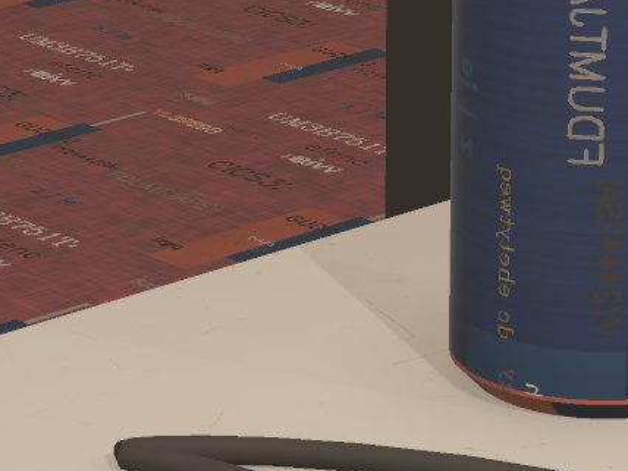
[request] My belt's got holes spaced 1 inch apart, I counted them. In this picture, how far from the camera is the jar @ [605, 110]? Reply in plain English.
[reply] The distance from the camera to the jar @ [605, 110] is 34.1 inches.
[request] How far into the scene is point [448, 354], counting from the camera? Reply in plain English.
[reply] Relative to the camera, point [448, 354] sits at a depth of 37 inches.
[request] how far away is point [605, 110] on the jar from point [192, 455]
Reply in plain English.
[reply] Between point [605, 110] on the jar and point [192, 455], the distance is 5 inches.
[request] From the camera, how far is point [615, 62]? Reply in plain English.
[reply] Point [615, 62] sits 33.9 inches from the camera.
